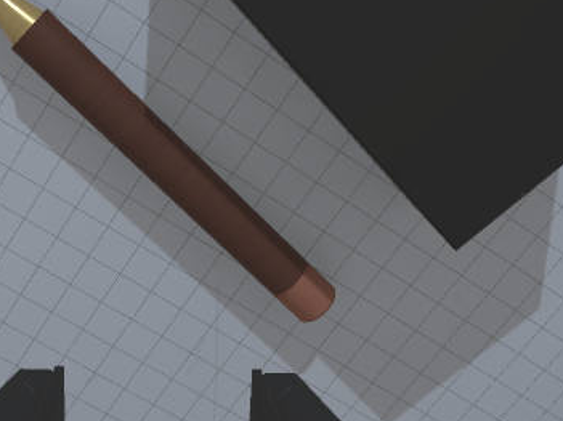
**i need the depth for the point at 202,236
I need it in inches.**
Approx. 10 inches

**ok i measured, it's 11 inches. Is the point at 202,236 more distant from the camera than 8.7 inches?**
Yes

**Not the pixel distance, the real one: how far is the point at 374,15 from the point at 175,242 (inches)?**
Approx. 3.9 inches

